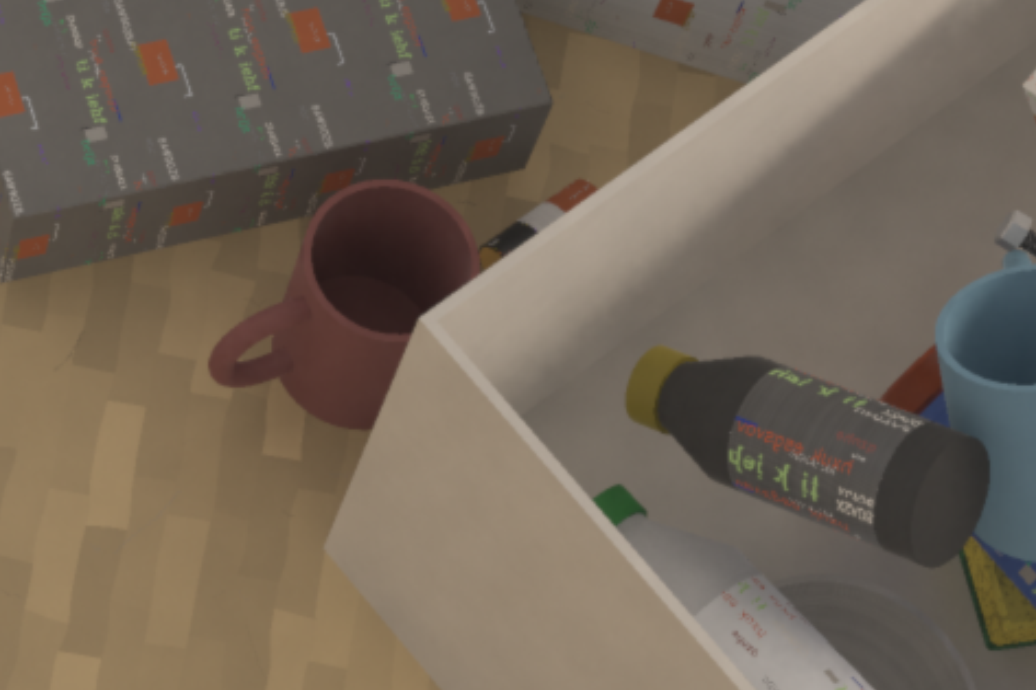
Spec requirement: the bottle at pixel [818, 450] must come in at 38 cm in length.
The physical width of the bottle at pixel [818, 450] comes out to 5 cm.
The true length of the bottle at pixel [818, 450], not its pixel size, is 13 cm.
